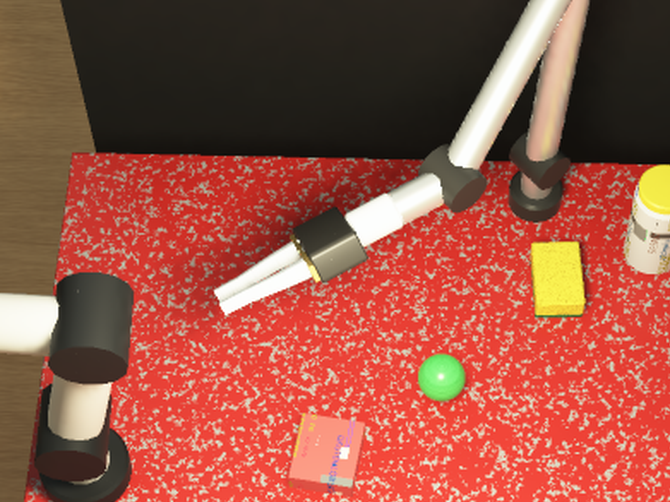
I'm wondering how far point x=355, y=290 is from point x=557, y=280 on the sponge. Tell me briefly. Straight line: 0.25 m.
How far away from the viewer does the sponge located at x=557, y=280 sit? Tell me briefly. Depth: 2.21 m.
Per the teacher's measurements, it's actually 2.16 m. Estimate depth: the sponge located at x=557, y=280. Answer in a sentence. That's 2.16 m.
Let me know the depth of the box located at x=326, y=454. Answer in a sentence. That's 2.05 m.
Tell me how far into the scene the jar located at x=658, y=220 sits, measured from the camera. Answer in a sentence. The camera is 2.09 m from the jar located at x=658, y=220.
